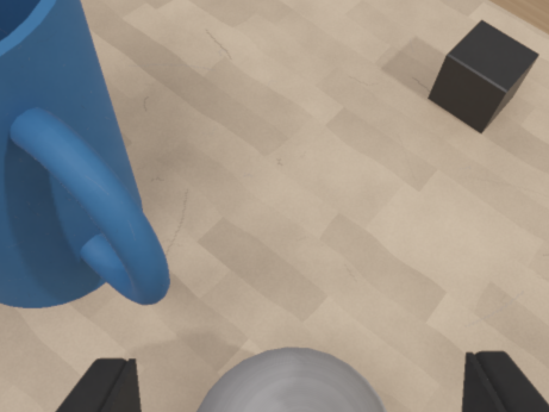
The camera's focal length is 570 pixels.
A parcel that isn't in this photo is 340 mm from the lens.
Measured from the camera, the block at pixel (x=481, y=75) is 227 mm away.
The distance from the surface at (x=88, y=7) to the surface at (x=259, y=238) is 144 mm.
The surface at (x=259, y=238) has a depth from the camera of 219 mm.
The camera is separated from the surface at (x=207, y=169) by 233 mm.
